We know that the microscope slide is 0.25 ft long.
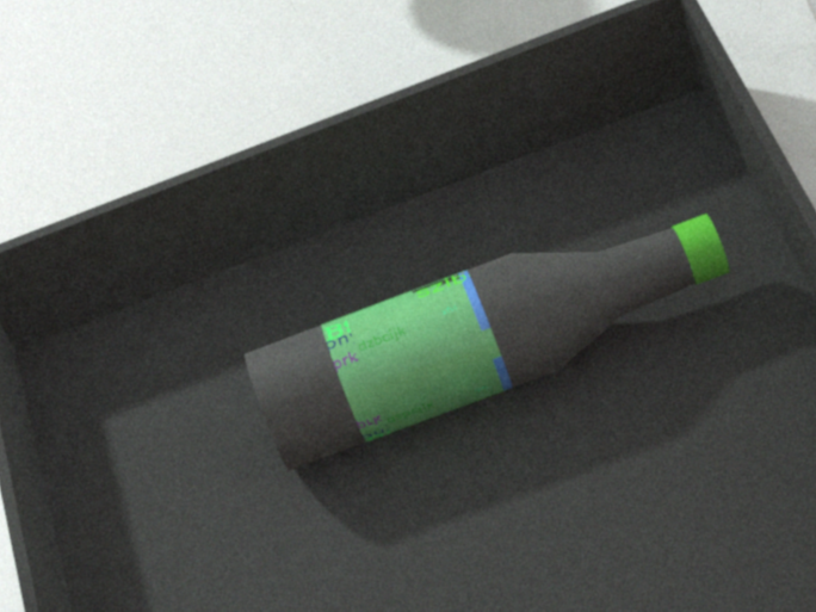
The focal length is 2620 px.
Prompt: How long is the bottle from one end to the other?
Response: That's around 0.8 ft.

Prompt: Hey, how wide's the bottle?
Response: About 0.2 ft across.

